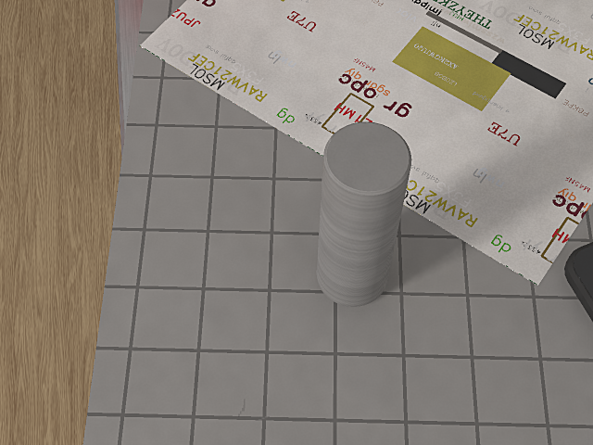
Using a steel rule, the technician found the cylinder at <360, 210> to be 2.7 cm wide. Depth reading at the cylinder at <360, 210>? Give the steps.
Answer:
Actual span ≈ 2.7 cm (given)
Edges: (321, 211), (399, 217)
Span in pixels = √((399 − 321)² + (217 − 211)²) = 78 px
Focal length ≈ 950 px
Depth = focal length × actual span / span in pixels = 950 × 2.7 / 78 = 32.9 cm
